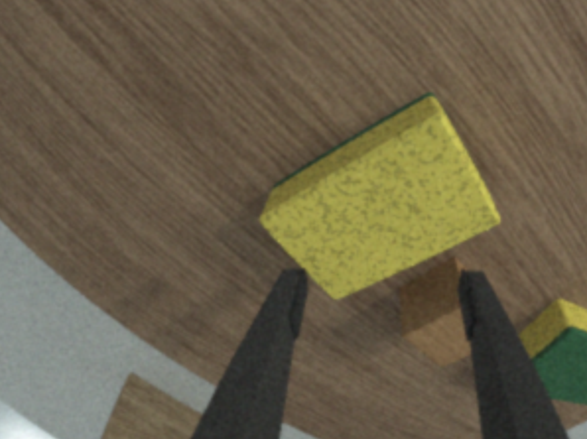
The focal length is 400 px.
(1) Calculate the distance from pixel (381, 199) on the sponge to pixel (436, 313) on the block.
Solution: About 77 millimetres.
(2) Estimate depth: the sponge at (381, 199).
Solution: About 168 millimetres.
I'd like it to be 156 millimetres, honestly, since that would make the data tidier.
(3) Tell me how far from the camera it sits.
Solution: About 168 millimetres.
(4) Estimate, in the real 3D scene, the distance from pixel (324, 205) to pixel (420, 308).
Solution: About 88 millimetres.
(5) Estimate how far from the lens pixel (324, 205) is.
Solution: About 175 millimetres.
